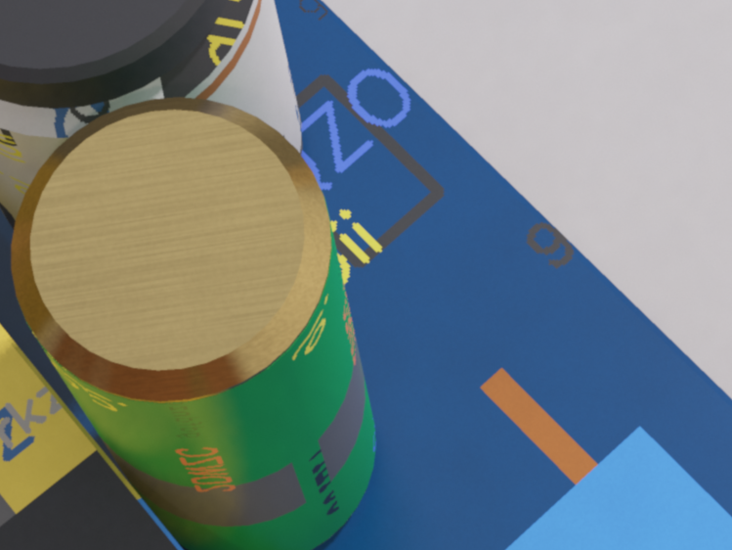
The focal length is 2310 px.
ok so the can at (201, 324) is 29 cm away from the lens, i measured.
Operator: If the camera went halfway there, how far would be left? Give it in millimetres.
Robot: 145 millimetres
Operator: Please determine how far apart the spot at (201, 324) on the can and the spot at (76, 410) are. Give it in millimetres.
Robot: 113 millimetres
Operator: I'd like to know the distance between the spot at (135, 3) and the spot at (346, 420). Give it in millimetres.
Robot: 70 millimetres
